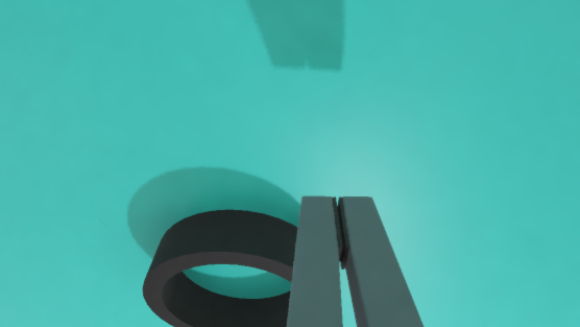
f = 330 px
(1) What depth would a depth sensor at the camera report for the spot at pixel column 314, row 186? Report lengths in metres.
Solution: 0.149
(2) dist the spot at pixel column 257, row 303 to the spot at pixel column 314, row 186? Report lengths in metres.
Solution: 0.107
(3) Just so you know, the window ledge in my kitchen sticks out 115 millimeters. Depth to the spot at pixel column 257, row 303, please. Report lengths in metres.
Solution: 0.213
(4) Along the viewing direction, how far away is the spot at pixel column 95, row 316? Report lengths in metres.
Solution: 0.241
